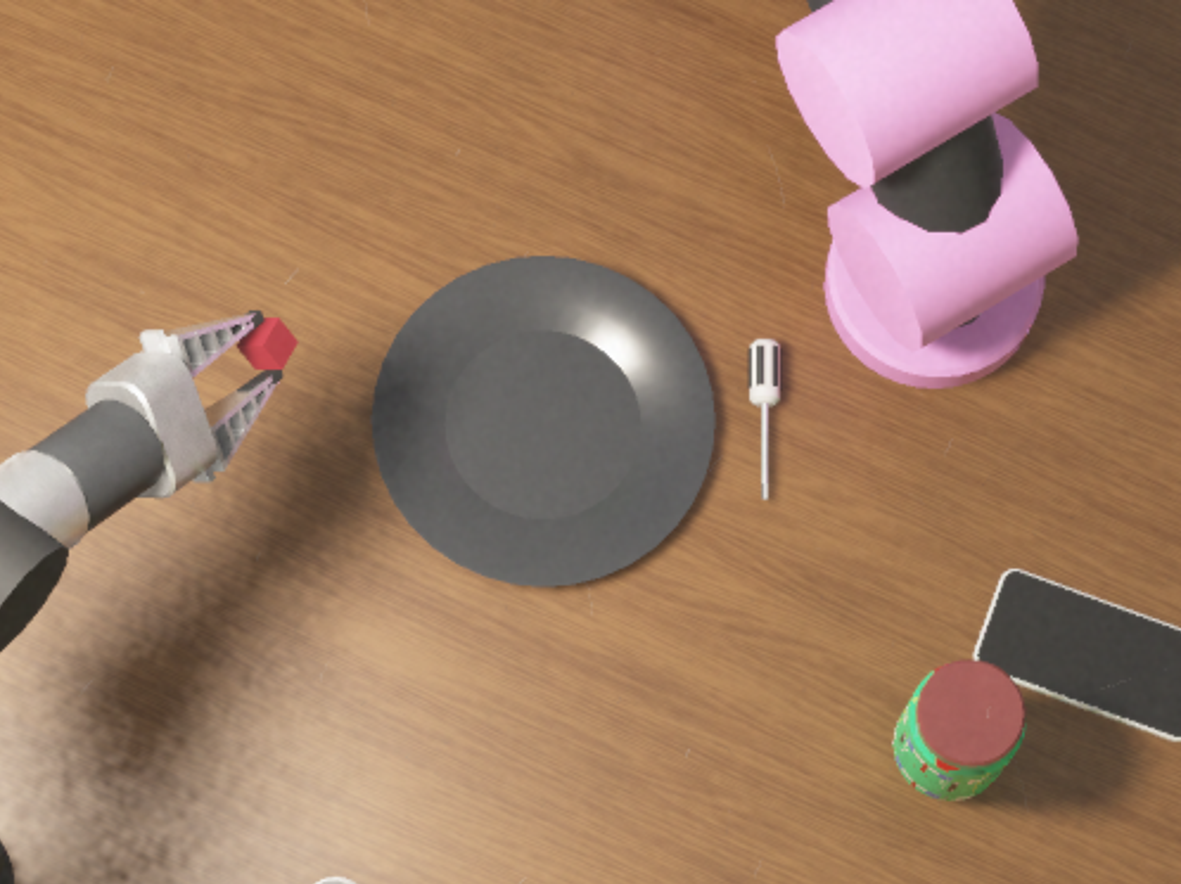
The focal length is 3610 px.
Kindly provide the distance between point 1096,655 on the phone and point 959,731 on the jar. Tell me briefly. Point 1096,655 on the phone and point 959,731 on the jar are 0.17 meters apart.
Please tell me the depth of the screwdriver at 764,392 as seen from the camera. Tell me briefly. The screwdriver at 764,392 has a depth from the camera of 2.35 meters.
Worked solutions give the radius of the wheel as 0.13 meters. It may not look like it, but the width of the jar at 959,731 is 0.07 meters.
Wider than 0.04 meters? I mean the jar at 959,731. yes
